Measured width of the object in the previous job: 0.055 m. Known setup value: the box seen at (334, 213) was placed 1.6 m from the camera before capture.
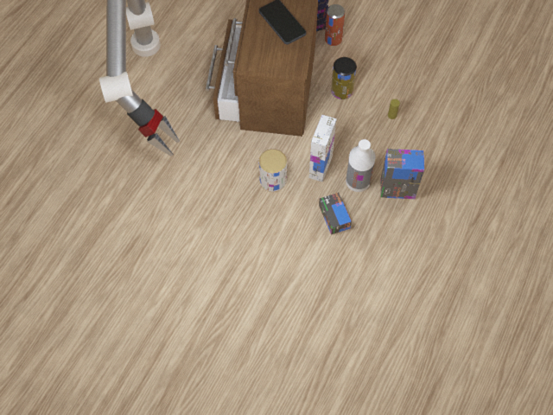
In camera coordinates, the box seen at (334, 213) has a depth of 1.6 m.
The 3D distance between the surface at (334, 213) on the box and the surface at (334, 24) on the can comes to 0.4 m.
